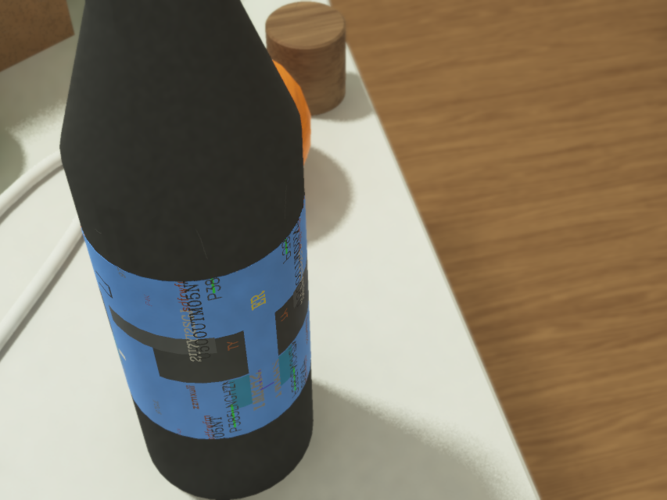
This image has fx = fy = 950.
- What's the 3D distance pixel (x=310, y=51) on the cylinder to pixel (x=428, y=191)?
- 131.4 cm
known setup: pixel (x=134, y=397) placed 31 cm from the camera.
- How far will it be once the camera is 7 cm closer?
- 24 cm
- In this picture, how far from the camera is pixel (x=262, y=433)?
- 30.9 cm
